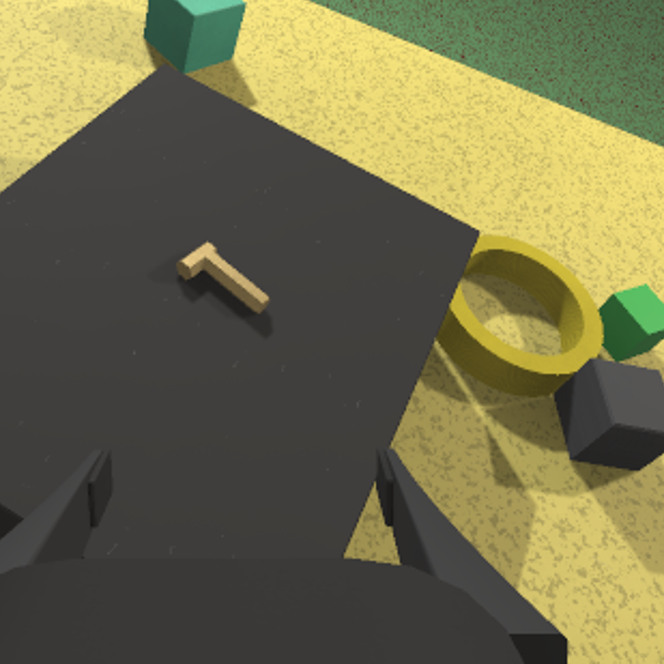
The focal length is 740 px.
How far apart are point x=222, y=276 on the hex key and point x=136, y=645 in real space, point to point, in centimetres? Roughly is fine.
22 cm
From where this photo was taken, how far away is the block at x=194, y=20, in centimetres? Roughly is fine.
46 cm
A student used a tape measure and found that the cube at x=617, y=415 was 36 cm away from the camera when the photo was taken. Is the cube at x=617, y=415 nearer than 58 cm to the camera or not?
Yep
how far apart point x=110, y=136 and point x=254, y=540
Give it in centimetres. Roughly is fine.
18 cm
